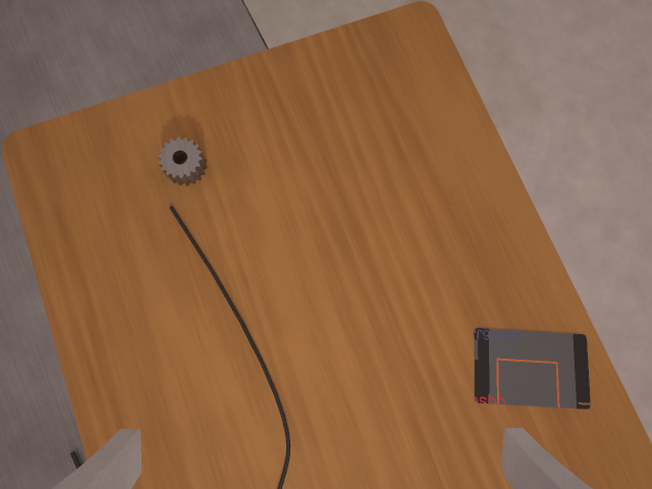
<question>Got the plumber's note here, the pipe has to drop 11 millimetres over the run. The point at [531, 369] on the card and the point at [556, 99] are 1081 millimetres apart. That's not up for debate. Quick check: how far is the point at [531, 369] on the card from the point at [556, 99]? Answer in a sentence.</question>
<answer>I get 1081 millimetres.</answer>
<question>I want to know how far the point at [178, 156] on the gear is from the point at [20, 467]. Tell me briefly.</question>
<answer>Straight line: 228 millimetres.</answer>
